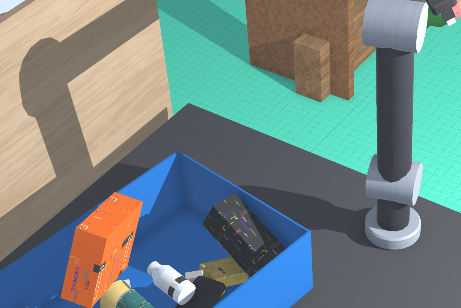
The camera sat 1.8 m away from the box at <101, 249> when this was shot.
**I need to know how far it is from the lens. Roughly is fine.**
1.8 m

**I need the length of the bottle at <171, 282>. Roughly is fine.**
0.1 m

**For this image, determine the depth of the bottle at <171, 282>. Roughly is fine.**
1.9 m

